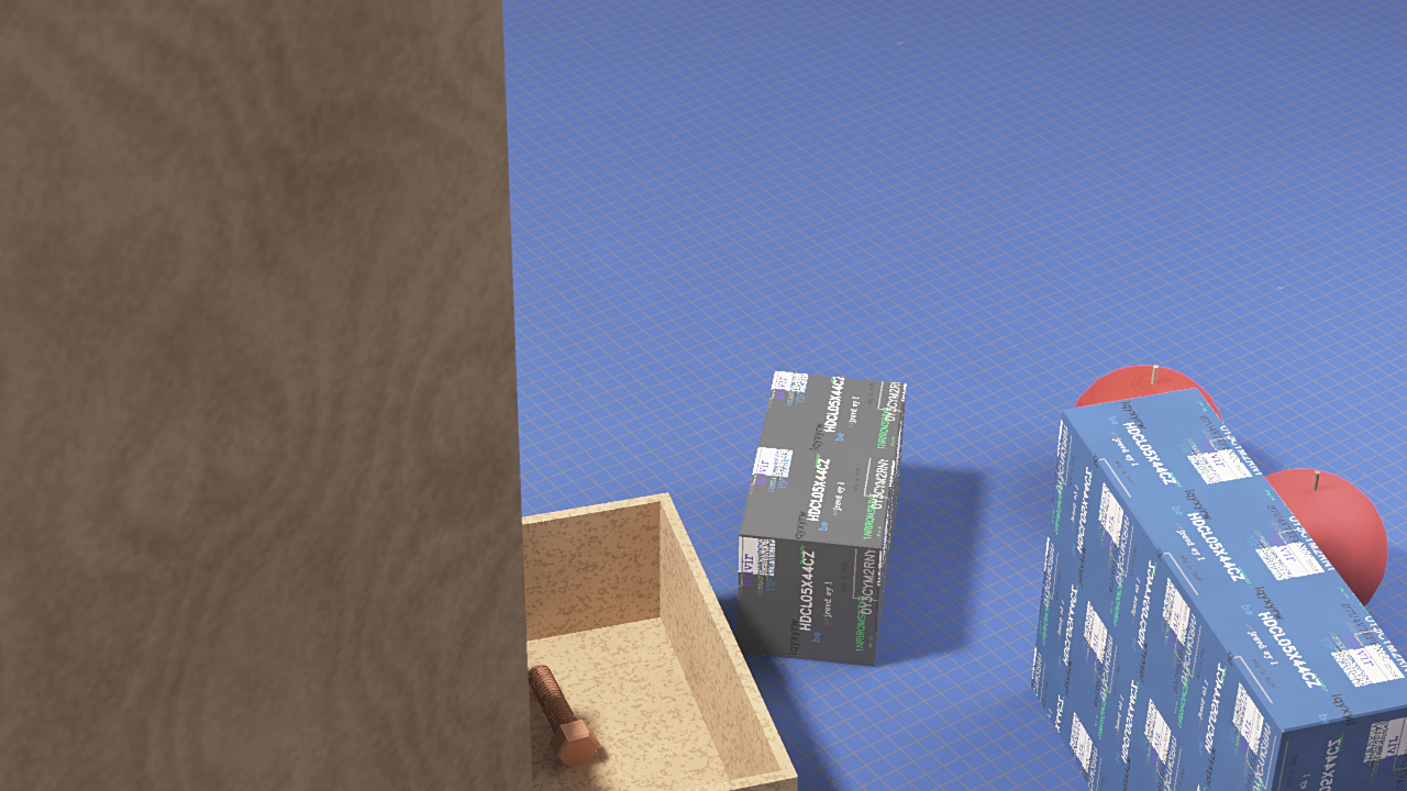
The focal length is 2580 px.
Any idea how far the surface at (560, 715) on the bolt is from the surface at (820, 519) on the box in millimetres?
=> 153 millimetres
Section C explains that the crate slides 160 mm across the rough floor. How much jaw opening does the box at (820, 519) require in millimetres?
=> 70 millimetres
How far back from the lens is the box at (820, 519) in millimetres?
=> 1212 millimetres
